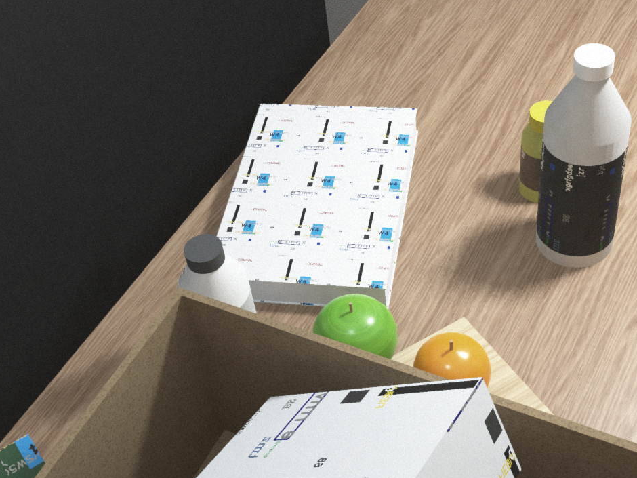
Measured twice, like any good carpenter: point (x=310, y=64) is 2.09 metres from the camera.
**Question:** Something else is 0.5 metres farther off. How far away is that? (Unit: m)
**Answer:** It works out to 2.59 metres.

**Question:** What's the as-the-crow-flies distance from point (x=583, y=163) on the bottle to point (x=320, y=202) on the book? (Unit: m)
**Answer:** Straight line: 0.31 metres.

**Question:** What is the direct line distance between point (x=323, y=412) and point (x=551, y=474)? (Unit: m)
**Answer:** I get 0.19 metres.

